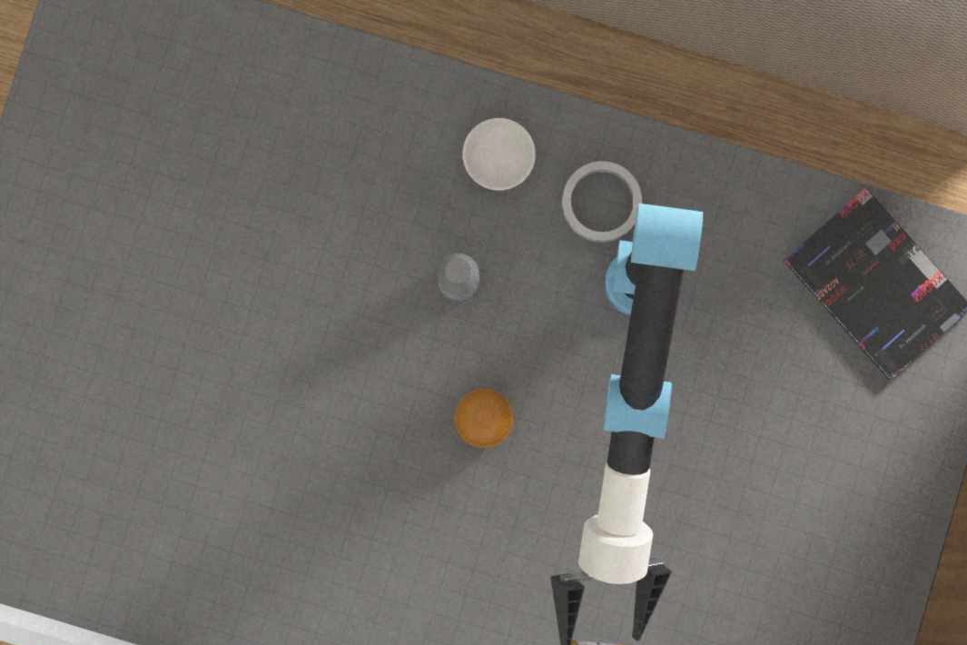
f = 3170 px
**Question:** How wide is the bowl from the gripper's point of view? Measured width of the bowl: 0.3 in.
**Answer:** About 0.3ft, going by the photo. Is 0.3 in a typo?

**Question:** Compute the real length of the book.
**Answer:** Estimated 0.6ft.

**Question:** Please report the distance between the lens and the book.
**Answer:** Somewhere near 12.6ft.

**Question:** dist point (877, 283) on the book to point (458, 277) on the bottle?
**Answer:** Close to 1.7ft.

